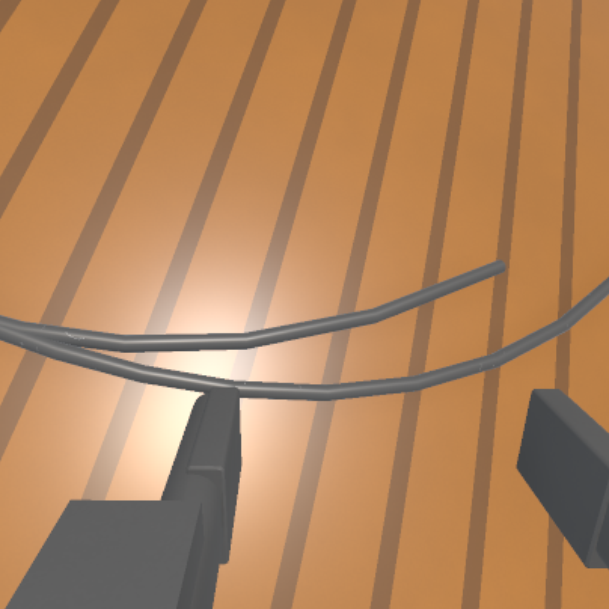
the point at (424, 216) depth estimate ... 7.4 inches.
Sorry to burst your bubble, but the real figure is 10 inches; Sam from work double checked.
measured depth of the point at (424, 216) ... 10 inches.
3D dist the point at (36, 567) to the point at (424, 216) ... 8.6 inches.
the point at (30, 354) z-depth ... 7 inches.
